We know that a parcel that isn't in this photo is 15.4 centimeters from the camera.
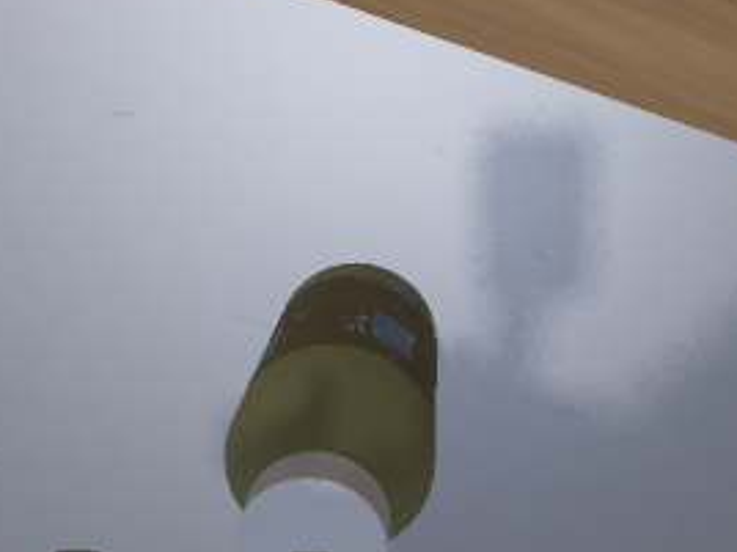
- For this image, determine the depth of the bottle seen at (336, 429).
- about 24 centimeters
